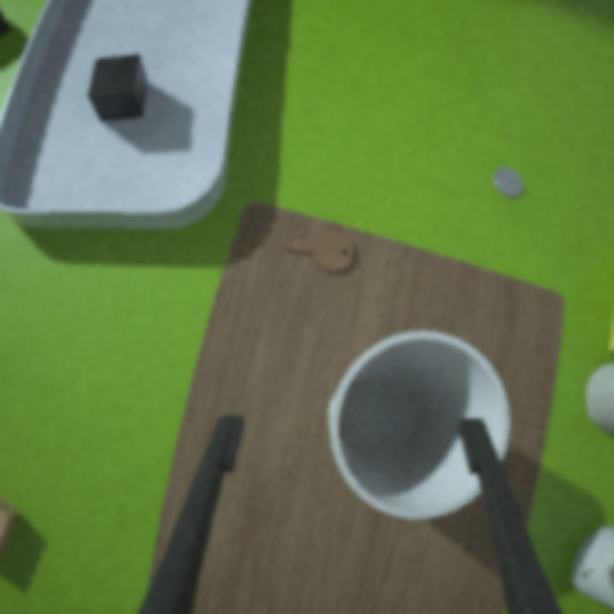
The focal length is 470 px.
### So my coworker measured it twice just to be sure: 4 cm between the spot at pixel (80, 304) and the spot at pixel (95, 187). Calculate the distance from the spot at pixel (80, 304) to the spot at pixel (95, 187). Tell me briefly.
It's 4 cm.

